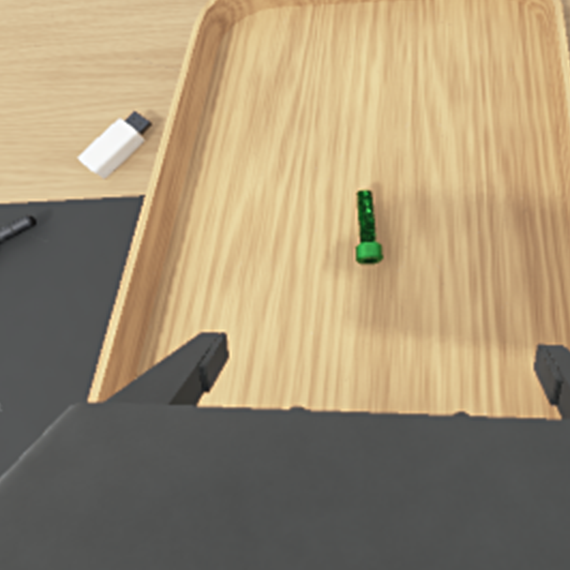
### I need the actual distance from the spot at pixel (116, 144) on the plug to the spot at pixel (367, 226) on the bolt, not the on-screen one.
150 millimeters

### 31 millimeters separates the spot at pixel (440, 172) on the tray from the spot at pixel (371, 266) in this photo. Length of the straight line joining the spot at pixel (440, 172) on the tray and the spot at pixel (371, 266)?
31 millimeters

